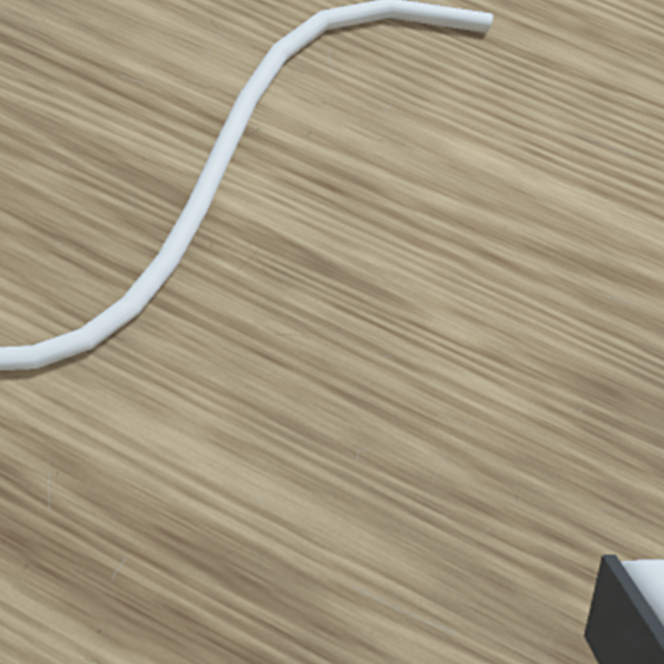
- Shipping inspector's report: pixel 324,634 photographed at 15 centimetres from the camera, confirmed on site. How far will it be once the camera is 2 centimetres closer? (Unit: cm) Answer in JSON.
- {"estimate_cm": 13}
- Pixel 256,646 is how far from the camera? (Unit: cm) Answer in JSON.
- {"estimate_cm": 14.7}
